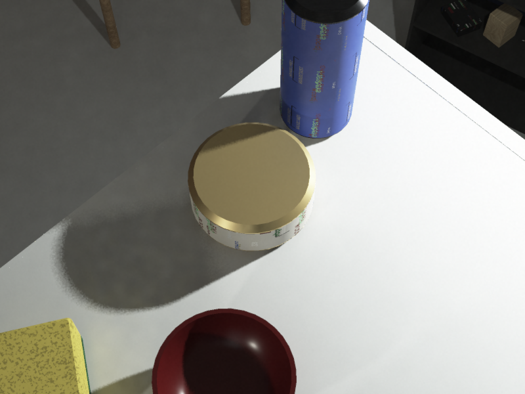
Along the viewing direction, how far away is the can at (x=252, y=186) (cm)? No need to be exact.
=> 56
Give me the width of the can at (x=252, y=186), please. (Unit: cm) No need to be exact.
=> 8
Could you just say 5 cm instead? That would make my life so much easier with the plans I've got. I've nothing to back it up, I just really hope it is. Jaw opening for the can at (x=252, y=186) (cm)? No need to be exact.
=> 8
